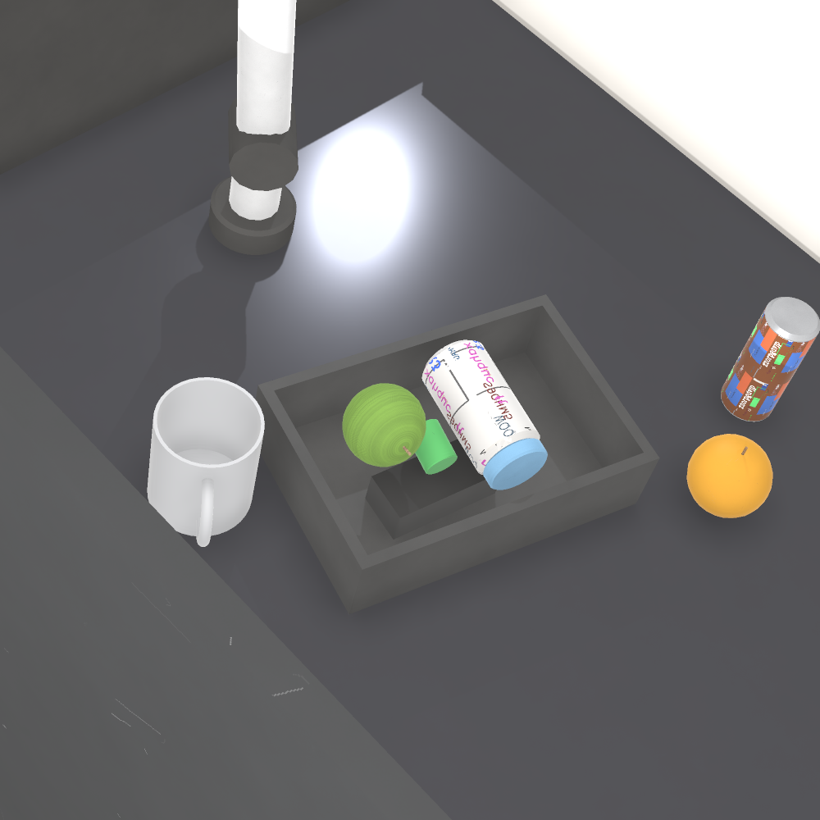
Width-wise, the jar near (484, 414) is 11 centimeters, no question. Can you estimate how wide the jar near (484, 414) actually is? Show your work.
Actual size ≈ 11.0 cm (from the question)
There's nothing to calculate: the width is 11.0 cm.
